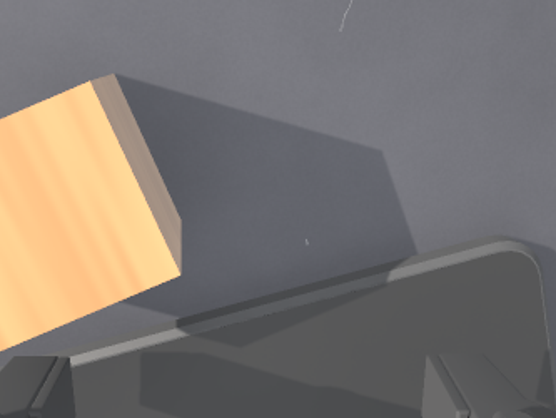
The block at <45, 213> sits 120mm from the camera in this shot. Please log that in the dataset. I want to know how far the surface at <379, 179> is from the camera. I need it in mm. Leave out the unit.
174
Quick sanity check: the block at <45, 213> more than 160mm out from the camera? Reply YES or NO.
NO
